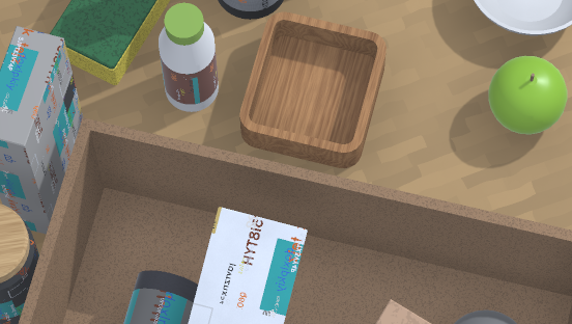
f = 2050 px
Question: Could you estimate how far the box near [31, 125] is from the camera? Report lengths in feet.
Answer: ~4.8 ft.

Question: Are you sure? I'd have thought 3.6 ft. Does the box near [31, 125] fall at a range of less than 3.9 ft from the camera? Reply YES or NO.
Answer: NO.

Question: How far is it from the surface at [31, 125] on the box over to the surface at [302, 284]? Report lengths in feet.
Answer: ~0.9 ft.

